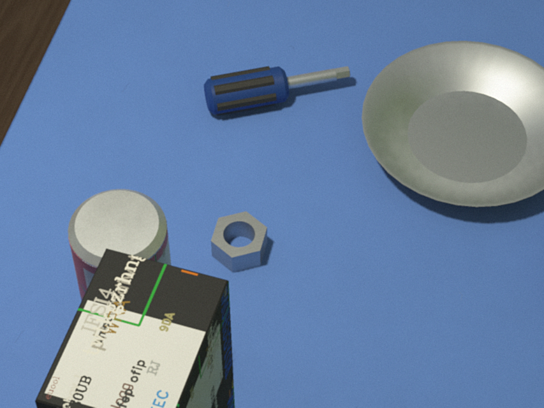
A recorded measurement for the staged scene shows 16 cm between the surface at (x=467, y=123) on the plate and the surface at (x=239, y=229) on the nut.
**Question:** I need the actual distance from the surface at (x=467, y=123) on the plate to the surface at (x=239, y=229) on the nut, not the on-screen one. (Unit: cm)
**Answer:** 16 cm

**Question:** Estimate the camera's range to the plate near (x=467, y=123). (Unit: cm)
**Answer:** 84.2 cm

